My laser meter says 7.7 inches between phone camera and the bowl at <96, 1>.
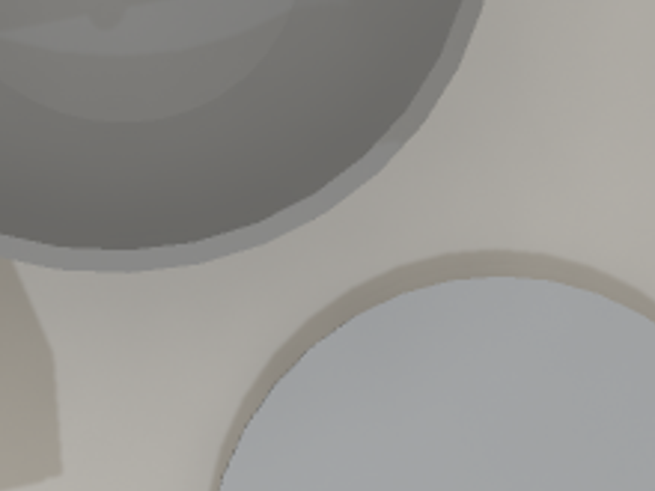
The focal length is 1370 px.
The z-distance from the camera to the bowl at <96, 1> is 7.7 inches.
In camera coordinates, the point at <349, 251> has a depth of 7.8 inches.
